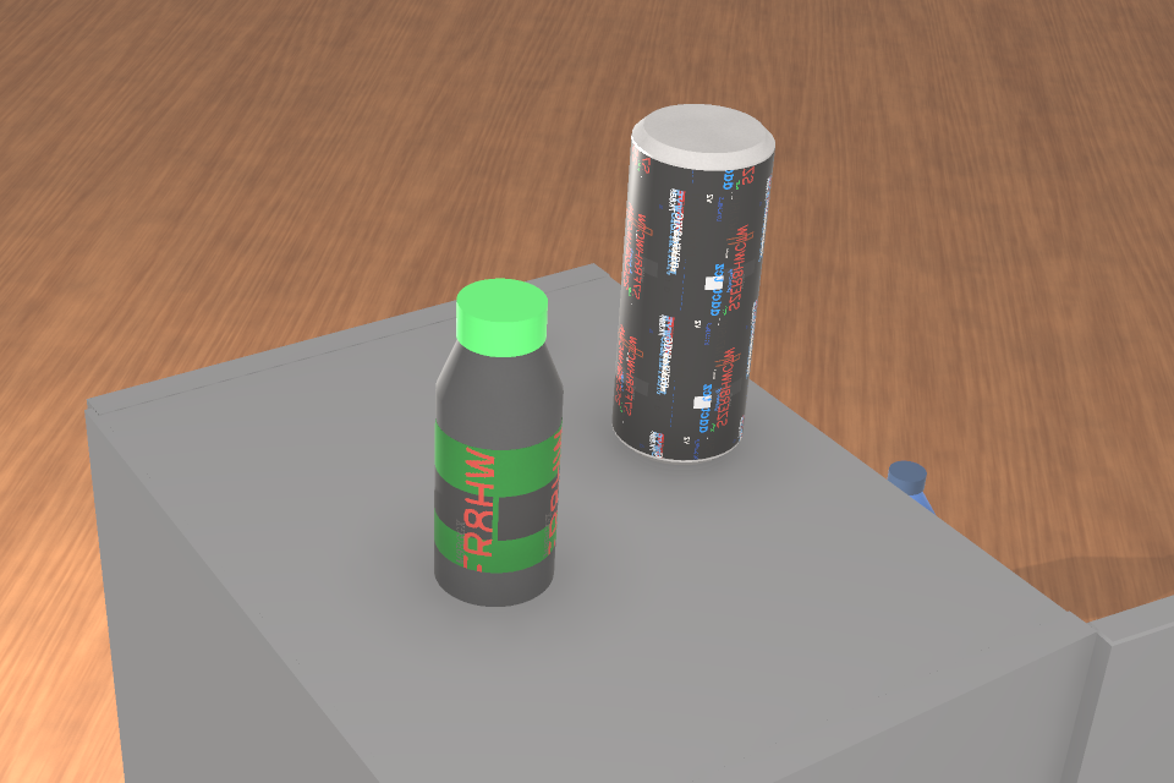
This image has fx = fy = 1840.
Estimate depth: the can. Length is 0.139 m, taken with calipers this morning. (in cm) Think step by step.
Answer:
True size ≈ 13.9 cm, as given
Edges: (680, 463), (705, 104)
Size in pixels = √((705 - 680)² + (463 - 104)²) = 360 px
Depth = focal length · true size / size in pixels = 1840 · 13.9 / 360 = 71.0 cm
